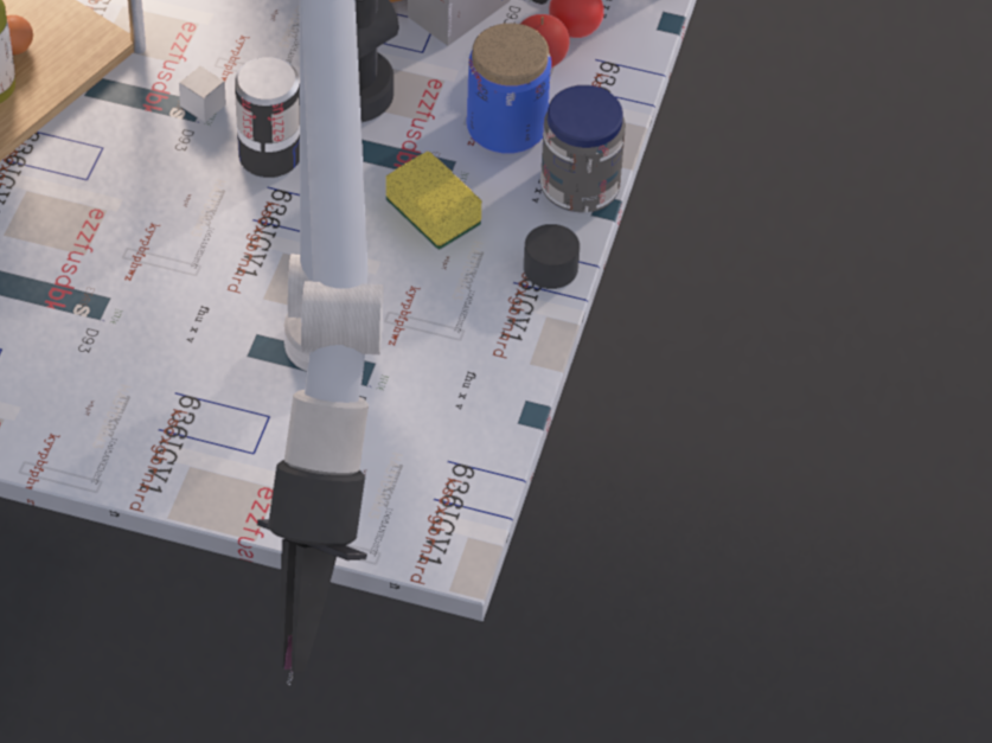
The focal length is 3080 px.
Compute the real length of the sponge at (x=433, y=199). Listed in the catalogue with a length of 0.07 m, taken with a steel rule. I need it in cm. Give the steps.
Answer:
Actual size ≈ 7.0 cm, as given
Answer: 7.0 cm
